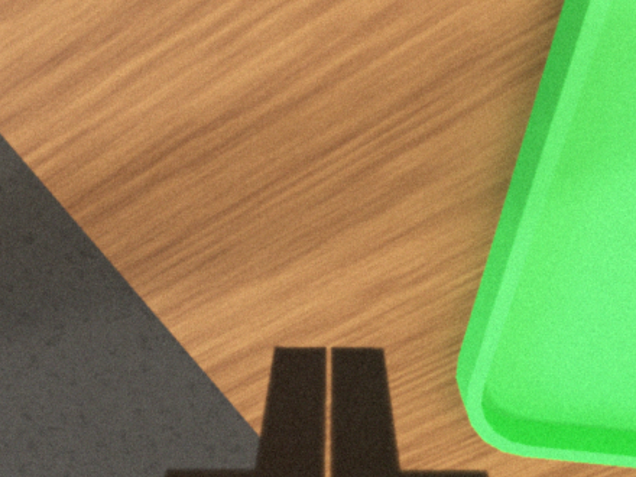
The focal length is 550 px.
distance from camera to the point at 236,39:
204 mm.
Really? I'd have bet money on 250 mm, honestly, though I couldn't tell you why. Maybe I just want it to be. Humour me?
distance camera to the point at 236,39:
204 mm.
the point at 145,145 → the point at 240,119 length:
39 mm.
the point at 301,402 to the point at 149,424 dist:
215 mm.
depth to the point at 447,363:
259 mm.
